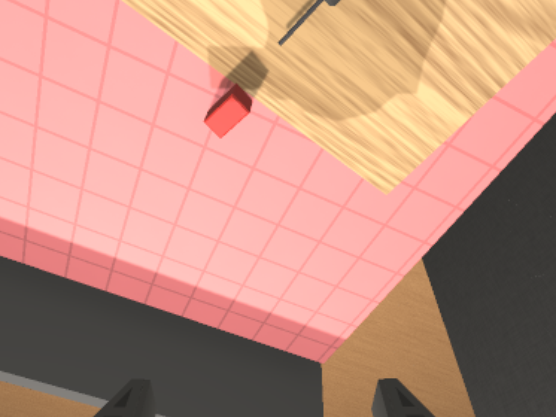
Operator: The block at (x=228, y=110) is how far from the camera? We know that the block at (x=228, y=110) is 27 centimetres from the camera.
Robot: 27 centimetres, as you mentioned.
